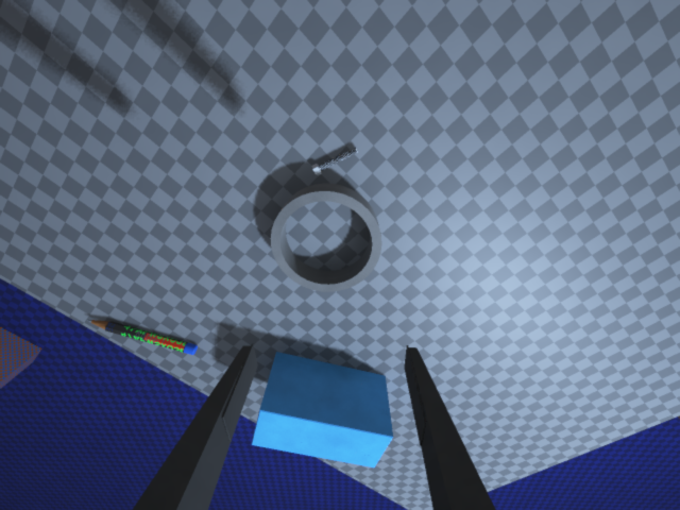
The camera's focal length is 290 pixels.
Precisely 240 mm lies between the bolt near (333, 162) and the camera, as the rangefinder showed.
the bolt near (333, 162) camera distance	240 mm
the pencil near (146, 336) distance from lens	330 mm
